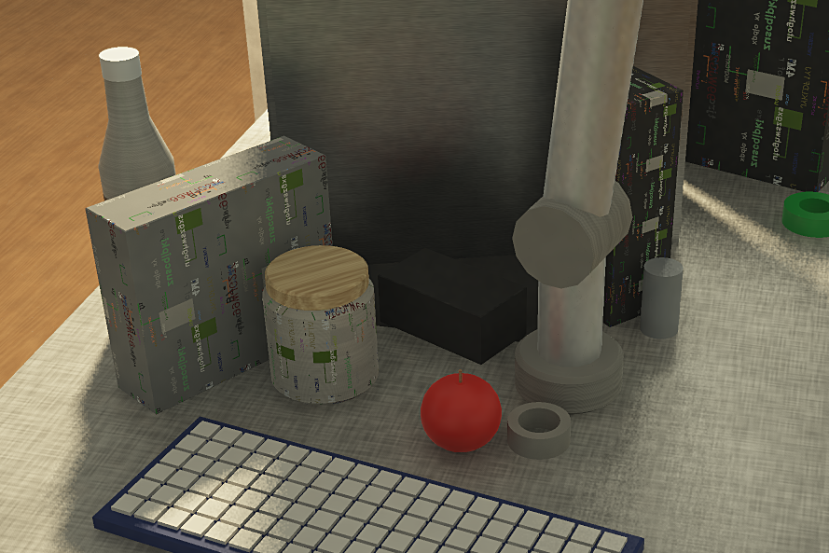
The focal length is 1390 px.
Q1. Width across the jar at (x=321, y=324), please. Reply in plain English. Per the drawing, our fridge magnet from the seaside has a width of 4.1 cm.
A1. I'd say 8.4 cm.

